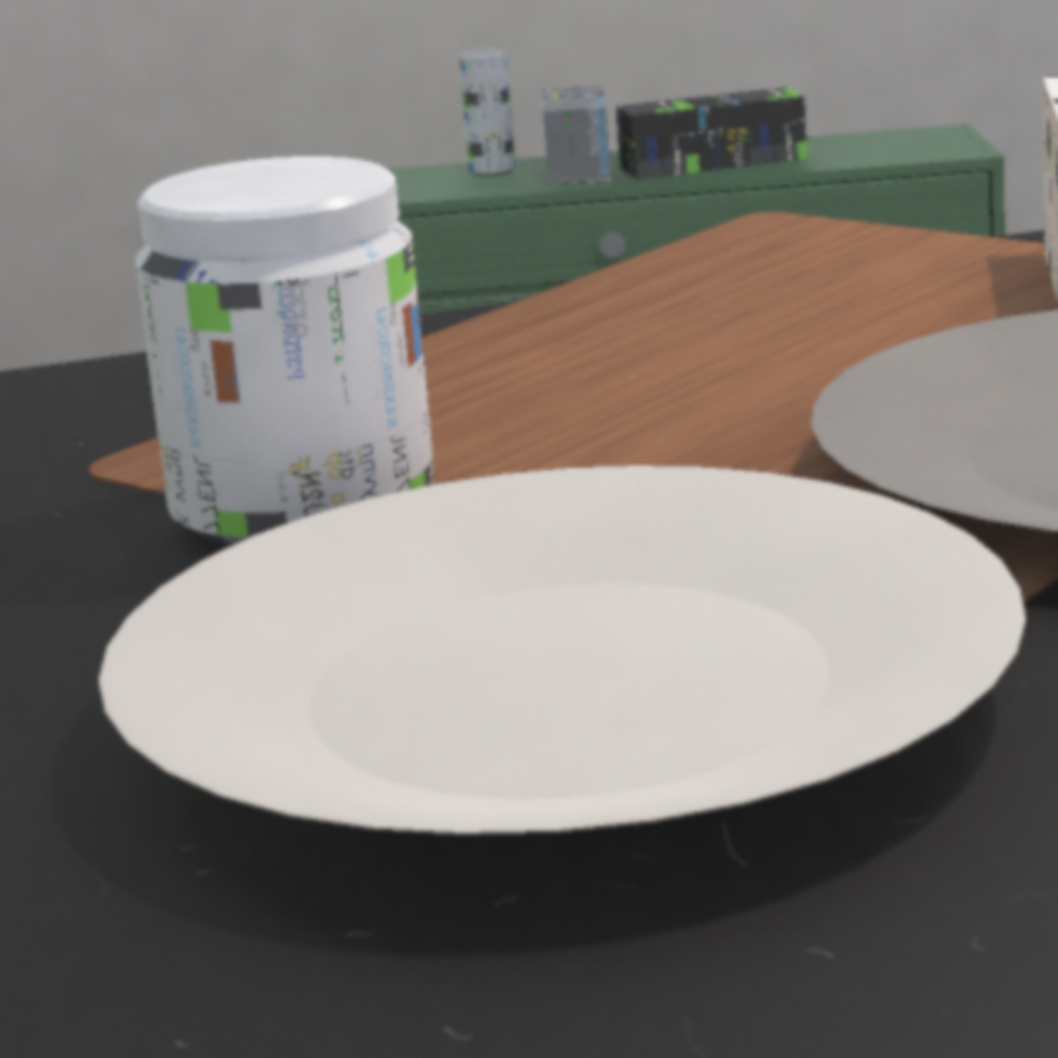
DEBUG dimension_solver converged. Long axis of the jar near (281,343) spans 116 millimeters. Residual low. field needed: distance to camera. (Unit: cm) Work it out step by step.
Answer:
Physical size ≈ 11.6 cm, as given
Edges: (260, 159), (308, 515)
Apparent size = √((308 − 260)² + (515 − 159)²) = 359 px
Focal length ≈ 2510 px
Depth = focal length × physical size / apparent size = 2510 × 11.6 / 359 = 81.1 cm
